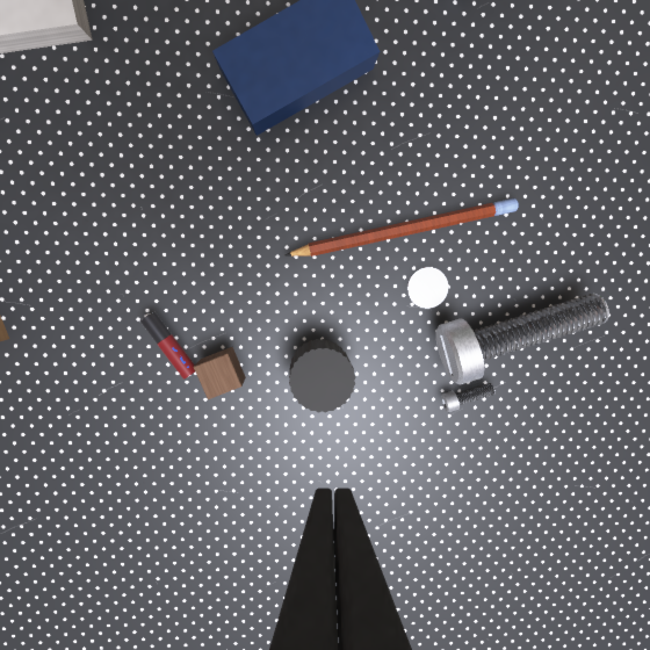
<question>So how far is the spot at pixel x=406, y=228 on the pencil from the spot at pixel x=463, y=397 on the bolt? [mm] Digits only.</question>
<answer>113</answer>
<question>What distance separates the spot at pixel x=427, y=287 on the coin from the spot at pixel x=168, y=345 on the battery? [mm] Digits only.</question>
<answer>163</answer>
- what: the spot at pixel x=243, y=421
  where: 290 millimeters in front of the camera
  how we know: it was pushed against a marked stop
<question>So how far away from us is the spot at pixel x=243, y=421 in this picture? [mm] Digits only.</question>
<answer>290</answer>
